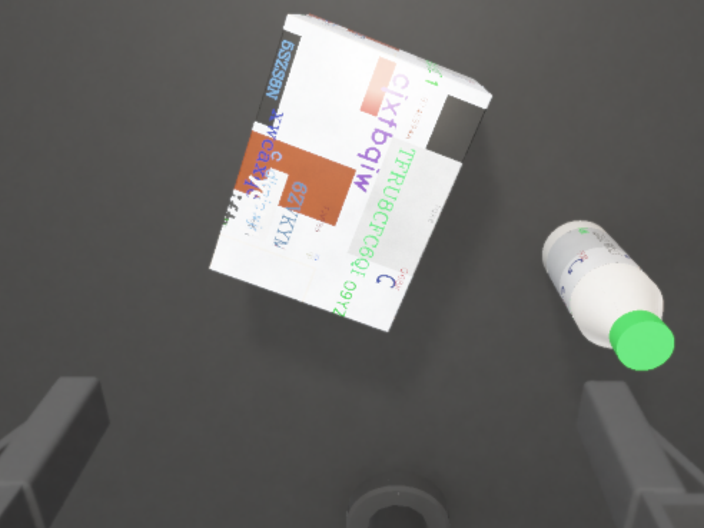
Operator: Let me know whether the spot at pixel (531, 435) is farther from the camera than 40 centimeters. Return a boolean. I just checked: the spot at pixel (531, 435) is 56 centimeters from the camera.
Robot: True.
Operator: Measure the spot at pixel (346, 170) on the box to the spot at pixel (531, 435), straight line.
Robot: ~32.9 centimeters.
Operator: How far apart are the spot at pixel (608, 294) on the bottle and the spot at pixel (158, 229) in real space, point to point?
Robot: ~35 centimeters.
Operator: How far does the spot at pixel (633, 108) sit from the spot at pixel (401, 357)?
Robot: ~27.6 centimeters.
